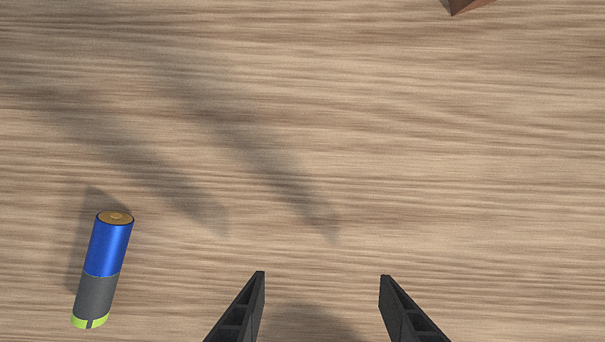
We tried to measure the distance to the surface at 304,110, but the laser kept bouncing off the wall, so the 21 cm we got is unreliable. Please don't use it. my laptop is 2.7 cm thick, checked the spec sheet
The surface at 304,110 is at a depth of 16 cm.
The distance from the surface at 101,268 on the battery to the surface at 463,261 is 20 cm.
